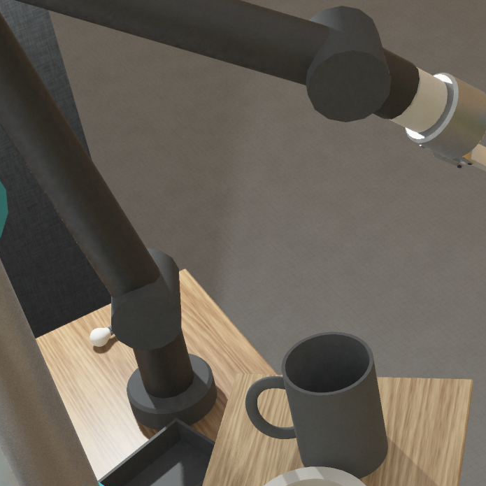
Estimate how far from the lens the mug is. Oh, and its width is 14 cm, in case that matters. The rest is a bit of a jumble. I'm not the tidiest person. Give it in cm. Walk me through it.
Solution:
Physical size ≈ 14.0 cm (given)
Endpoints: (251, 420), (380, 399)
Size in pixels = √((380 − 251)² + (420 − 399)²) = 131 px
Focal length ≈ 1520 px
Distance from the camera = focal length × physical size ÷ size in pixels = 1520 × 14.0 ÷ 131 = 162.4 cm
